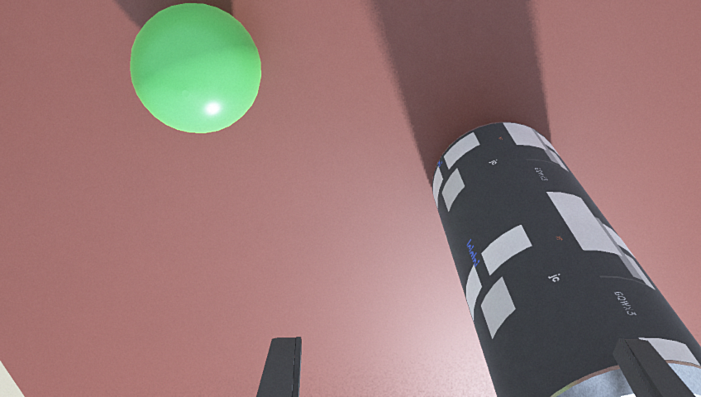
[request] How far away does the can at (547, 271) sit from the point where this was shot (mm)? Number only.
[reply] 162
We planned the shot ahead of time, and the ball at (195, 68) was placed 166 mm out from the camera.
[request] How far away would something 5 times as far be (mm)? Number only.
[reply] 830
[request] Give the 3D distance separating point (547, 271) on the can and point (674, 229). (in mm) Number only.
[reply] 136
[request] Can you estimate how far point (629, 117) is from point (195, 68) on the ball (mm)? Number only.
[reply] 158
